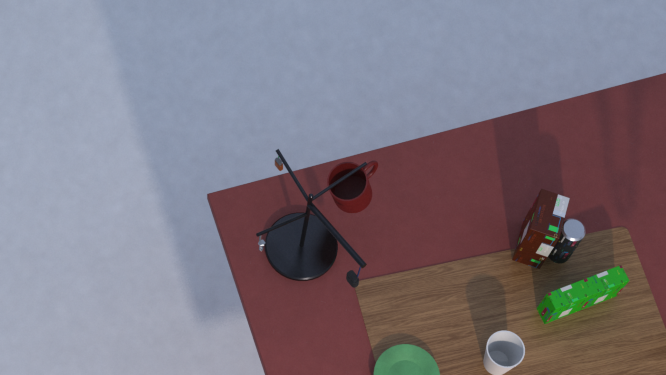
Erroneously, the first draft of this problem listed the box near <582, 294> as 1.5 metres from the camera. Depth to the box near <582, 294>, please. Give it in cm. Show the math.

True size ~ 20.3 cm
Edge pixels: (538, 311), (627, 276)
Apparent size = sqrt((627 - 538)**2 + (311 - 276)**2) = 96 px
Focal length ~ 1280 px
Depth = focal length * true size / apparent size = 1280 * 20.3 / 96 = 270.7 cm
